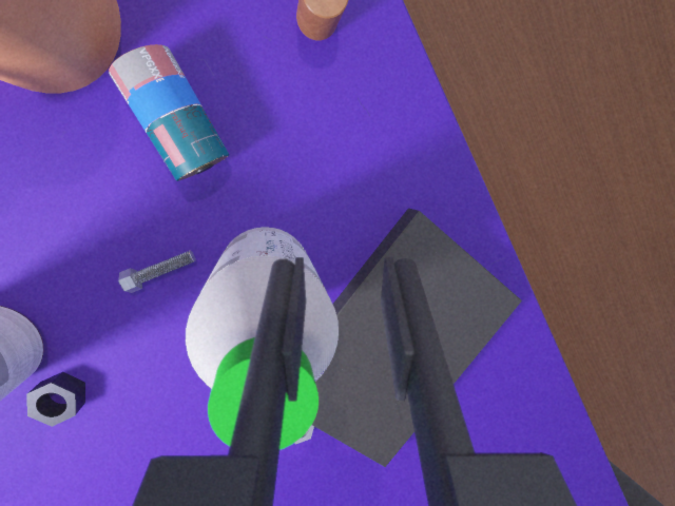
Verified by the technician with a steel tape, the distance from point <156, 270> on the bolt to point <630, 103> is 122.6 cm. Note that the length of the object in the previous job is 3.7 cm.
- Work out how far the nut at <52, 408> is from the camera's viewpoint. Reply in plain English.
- The nut at <52, 408> sits 22.8 cm from the camera.
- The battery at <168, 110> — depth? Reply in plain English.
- The camera depth at the battery at <168, 110> is 18.2 cm.
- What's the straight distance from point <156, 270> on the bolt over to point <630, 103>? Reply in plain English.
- The straight-line distance between point <156, 270> on the bolt and point <630, 103> is 122.6 cm.
